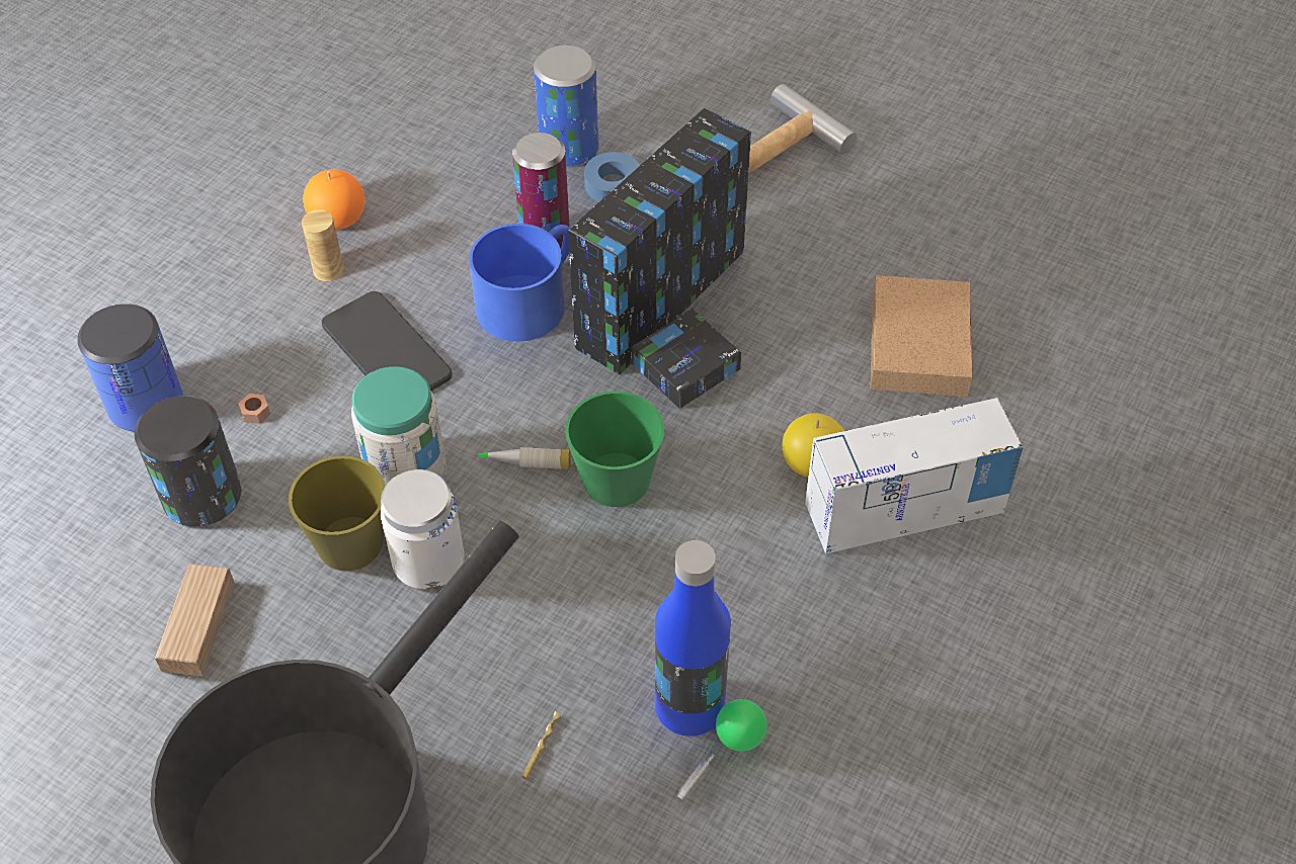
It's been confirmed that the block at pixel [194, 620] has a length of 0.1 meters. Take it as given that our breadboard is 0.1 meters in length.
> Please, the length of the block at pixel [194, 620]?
0.1 meters
